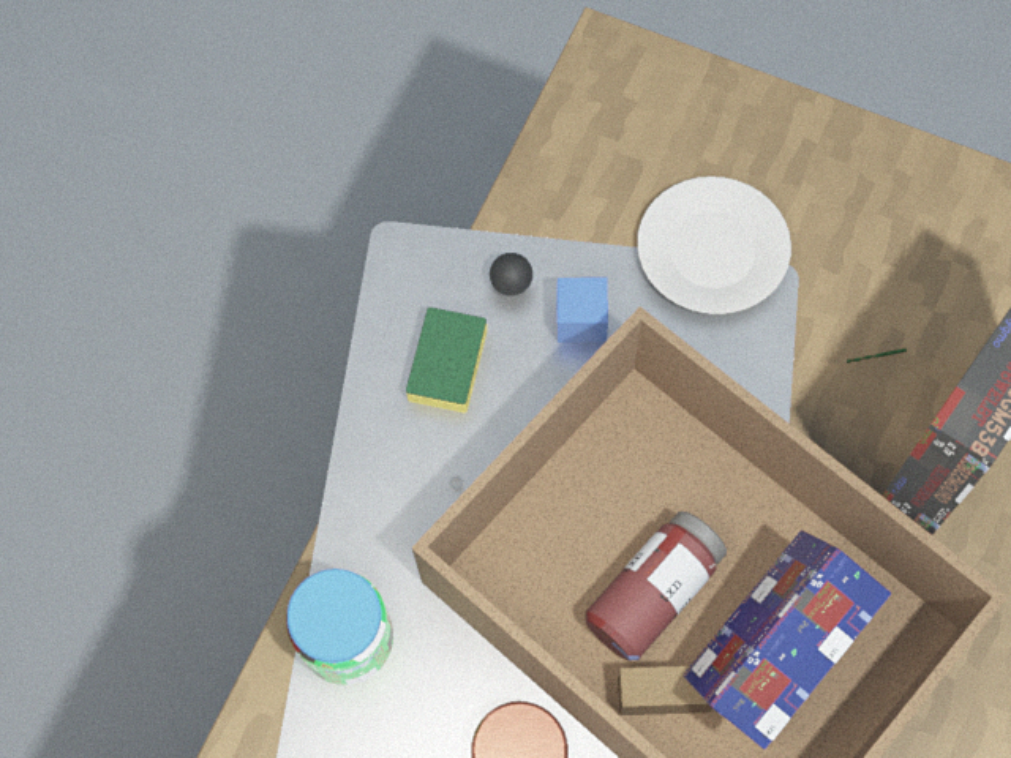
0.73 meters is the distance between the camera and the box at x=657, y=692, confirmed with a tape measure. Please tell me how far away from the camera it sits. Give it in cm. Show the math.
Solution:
Distance from the camera ≈ 73.0 cm (given)
There's nothing to calculate: the depth is 73.0 cm.
